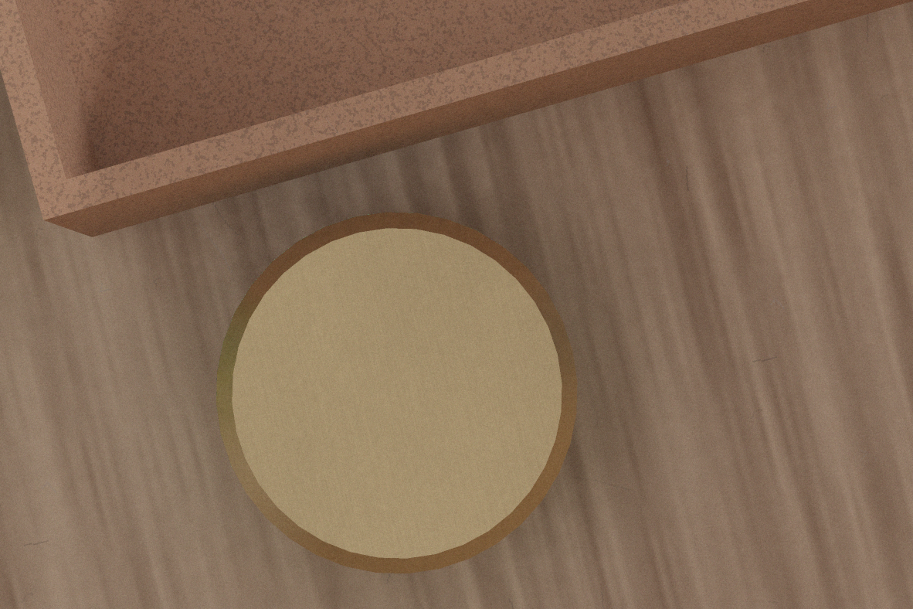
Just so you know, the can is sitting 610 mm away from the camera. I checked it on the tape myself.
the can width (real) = 109 mm
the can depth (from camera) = 610 mm
